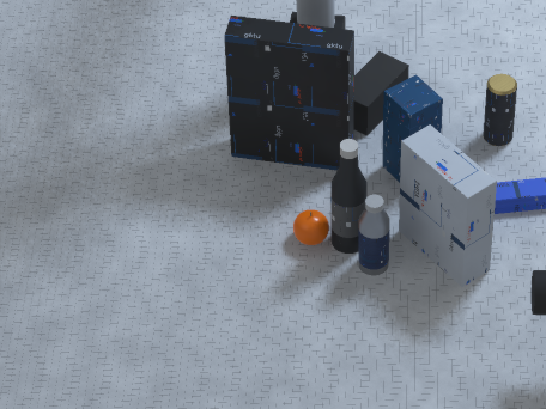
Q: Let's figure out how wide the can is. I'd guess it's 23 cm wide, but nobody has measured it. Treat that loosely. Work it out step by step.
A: Depth ≈ 357.8 cm
Opposite edges: (485, 108), (513, 110)
Size in pixels = √((513 - 485)² + (110 - 108)²) = 28 px
Focal length ≈ 2050 px
Real size = depth · size in pixels / focal length = 357.8 · 28 / 2050 = 4.9 cm
